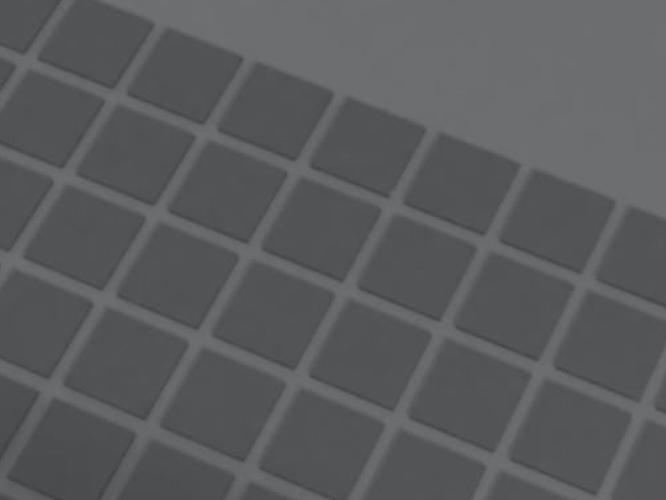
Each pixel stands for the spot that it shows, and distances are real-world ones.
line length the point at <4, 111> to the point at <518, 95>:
95 mm
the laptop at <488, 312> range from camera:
399 mm
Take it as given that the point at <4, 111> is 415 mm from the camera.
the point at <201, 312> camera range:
393 mm
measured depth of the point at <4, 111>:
415 mm
